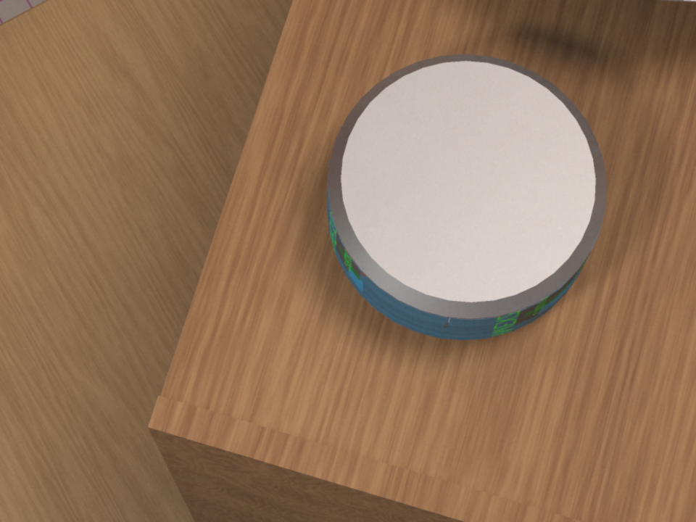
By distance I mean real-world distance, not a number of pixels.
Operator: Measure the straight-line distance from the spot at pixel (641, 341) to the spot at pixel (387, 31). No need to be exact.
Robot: 0.13 metres
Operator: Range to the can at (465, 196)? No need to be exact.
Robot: 0.53 metres
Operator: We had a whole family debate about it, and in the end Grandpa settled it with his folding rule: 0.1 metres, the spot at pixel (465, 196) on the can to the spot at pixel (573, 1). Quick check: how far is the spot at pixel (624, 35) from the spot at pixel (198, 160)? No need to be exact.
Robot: 0.42 metres
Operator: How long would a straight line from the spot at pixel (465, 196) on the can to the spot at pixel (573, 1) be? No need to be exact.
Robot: 0.1 metres
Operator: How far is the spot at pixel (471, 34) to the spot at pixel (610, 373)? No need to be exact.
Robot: 0.13 metres
